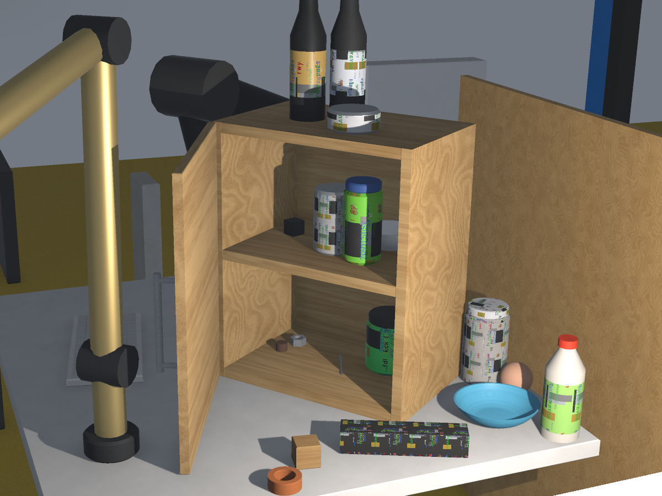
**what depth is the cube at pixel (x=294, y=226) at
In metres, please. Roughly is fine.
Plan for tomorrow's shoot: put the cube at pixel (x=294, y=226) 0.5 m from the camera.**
1.9

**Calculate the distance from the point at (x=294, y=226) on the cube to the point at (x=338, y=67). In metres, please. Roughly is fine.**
0.3

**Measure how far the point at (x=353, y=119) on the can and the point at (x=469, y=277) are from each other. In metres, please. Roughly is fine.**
1

